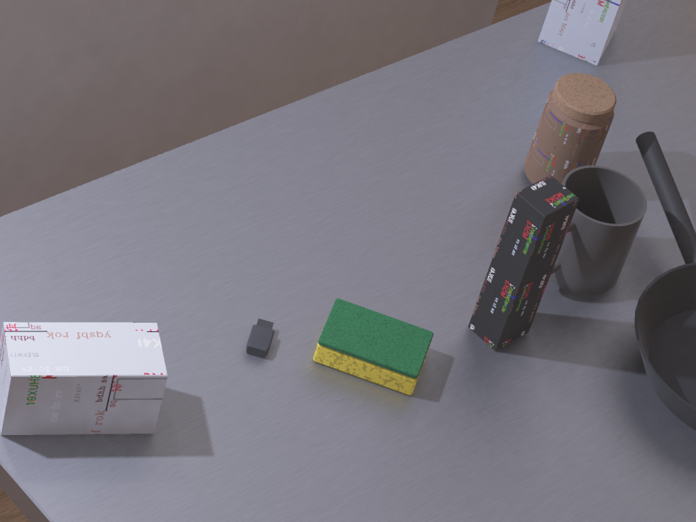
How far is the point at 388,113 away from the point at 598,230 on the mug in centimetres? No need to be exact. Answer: 31 centimetres
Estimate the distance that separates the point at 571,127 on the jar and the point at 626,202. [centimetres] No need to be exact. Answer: 10 centimetres
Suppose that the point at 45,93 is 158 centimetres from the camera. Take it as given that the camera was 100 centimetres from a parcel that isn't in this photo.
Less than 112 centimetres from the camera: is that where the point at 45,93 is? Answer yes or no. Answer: no
